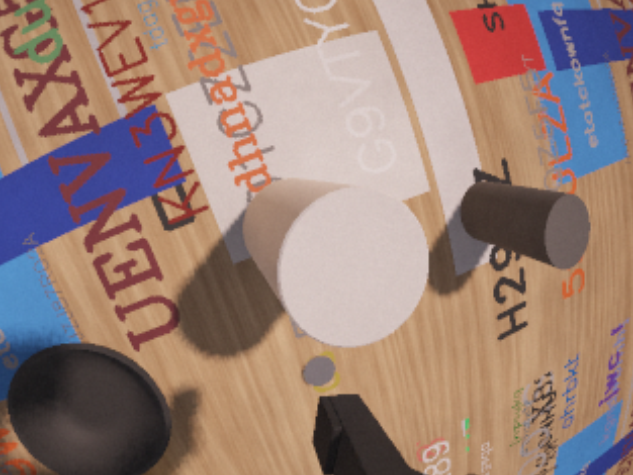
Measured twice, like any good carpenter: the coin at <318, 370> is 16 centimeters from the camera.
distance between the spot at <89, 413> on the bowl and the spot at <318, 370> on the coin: 9.2 centimeters.
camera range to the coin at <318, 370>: 16 centimeters.
